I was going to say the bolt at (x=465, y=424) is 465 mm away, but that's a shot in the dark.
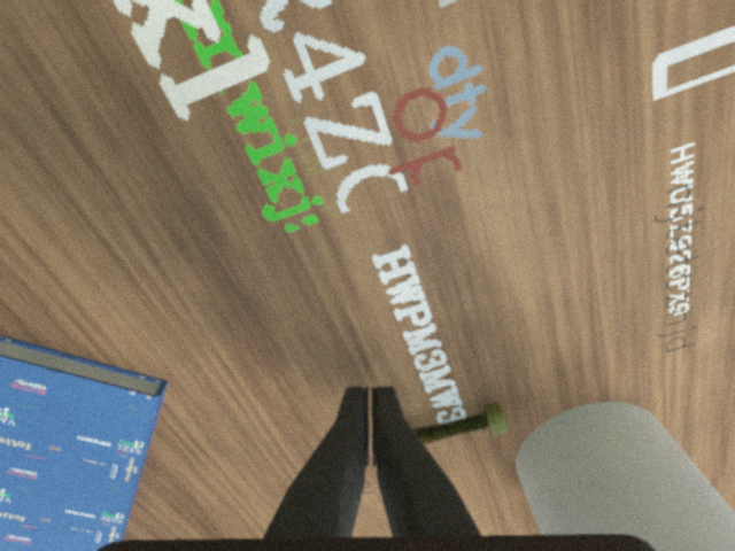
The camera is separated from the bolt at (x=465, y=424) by 168 mm.
